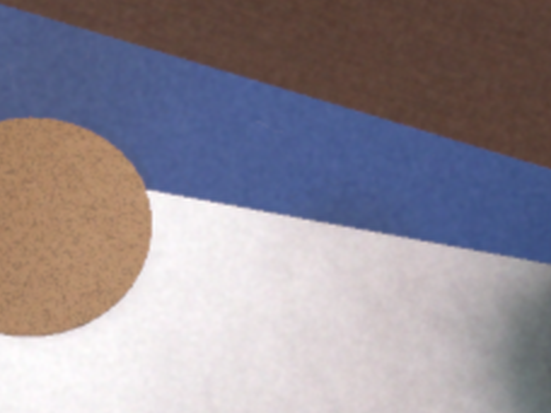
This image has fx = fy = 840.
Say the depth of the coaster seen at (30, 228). Approx. 0.348 meters.
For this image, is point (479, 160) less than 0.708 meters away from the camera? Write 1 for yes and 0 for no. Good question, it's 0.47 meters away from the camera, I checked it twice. 1.
